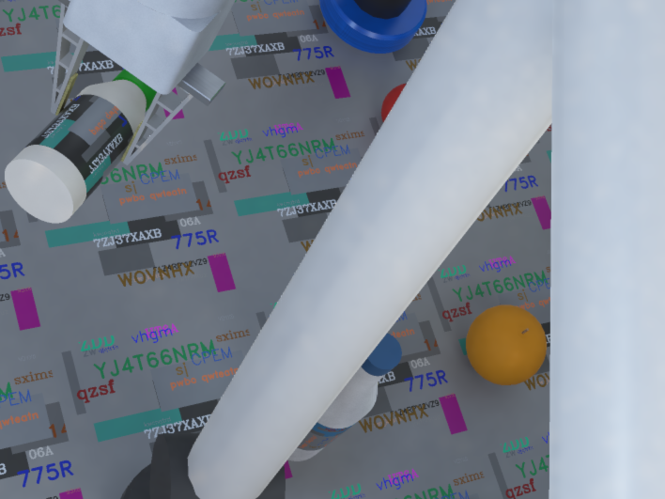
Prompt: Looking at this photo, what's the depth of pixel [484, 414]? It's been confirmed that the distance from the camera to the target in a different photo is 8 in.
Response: 47 in

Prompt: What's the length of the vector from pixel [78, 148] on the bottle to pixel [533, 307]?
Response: 25.5 in

